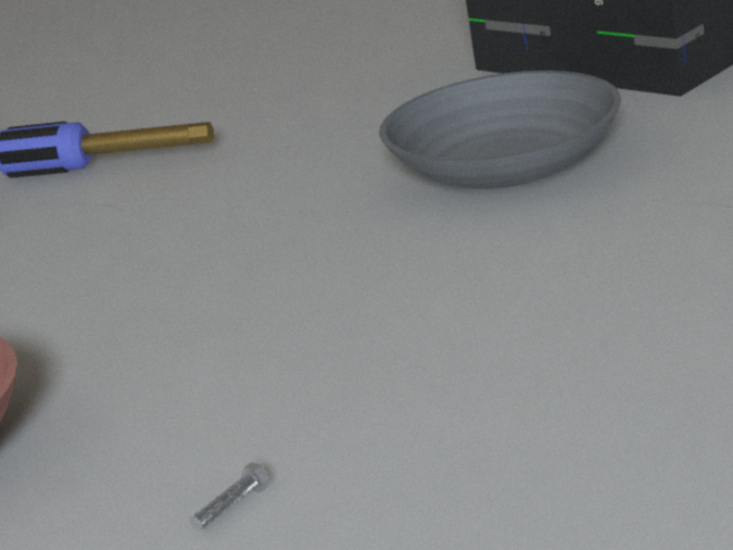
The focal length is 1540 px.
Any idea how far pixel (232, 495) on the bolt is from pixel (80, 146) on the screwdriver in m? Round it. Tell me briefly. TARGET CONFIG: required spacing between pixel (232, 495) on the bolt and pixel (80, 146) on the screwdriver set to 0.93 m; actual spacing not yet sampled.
Estimated: 0.32 m.
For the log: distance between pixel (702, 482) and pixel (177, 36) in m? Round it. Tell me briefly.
0.58 m or so.
